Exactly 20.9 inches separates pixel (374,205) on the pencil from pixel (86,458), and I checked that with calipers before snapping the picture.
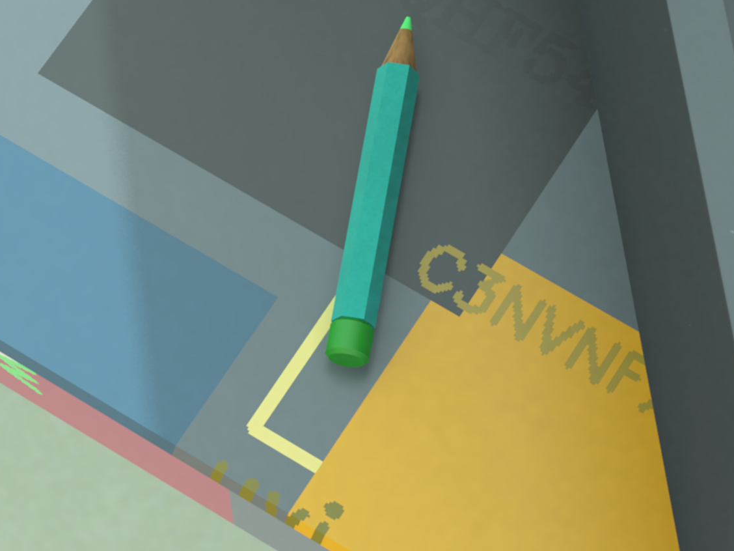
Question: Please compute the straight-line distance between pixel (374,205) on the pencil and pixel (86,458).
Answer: 20.9 inches.

